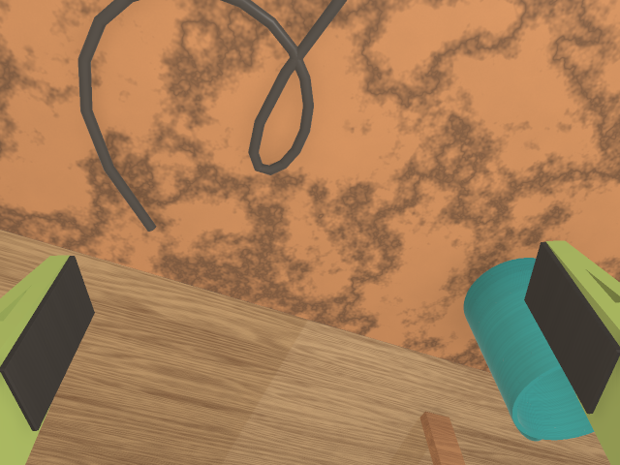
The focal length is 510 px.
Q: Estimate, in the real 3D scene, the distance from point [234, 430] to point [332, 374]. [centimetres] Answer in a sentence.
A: A string stretched from point [234, 430] to point [332, 374] would measure 45.7 cm.
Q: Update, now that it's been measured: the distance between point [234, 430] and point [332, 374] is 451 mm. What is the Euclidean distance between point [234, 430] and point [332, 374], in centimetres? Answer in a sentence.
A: Taking depth into account, point [234, 430] and point [332, 374] are 45.1 cm apart.
